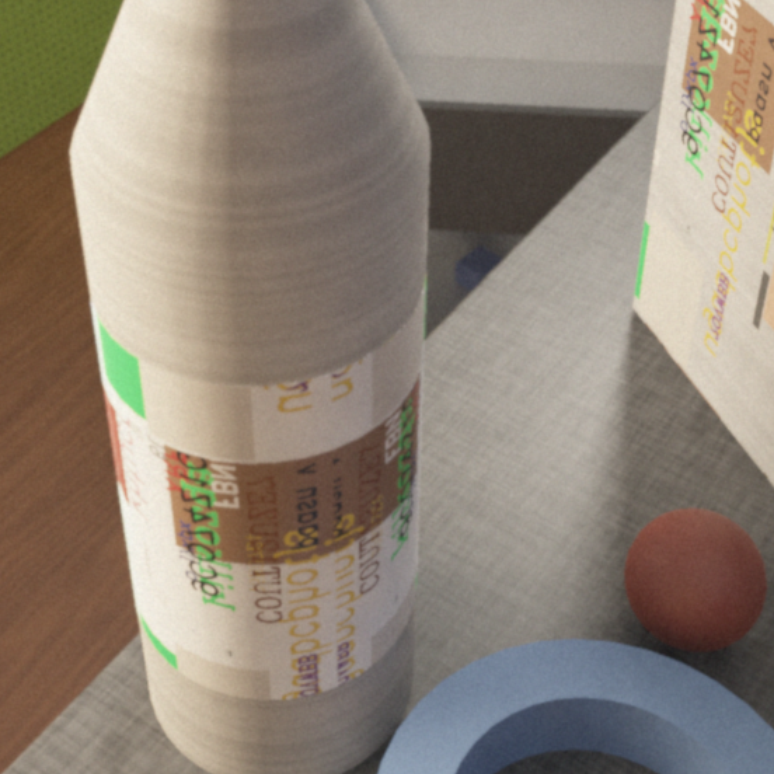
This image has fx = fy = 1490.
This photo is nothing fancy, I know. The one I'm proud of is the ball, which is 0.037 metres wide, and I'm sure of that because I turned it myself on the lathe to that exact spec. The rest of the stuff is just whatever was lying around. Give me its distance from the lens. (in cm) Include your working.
Real size = 3.7 cm (from the question)
Opposite edges: (624, 580), (766, 580)
Apparent size = 766 − 624 = 142 px
Depth = focal length × real size ÷ apparent size = 1490 × 3.7 ÷ 142 = 38.8 cm
